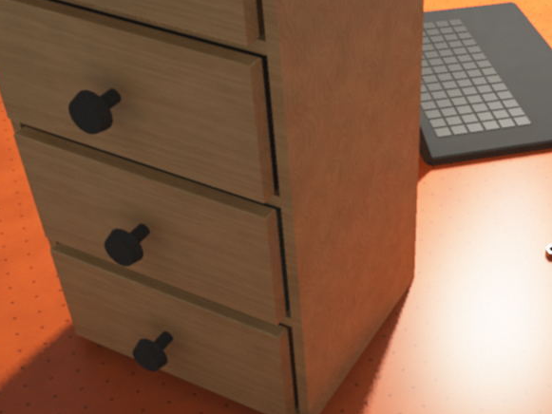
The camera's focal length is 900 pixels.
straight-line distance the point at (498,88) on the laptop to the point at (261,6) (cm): 62.1
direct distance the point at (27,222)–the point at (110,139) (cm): 36.2
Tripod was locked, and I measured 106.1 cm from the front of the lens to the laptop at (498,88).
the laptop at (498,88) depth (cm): 106.1
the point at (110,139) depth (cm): 61.4
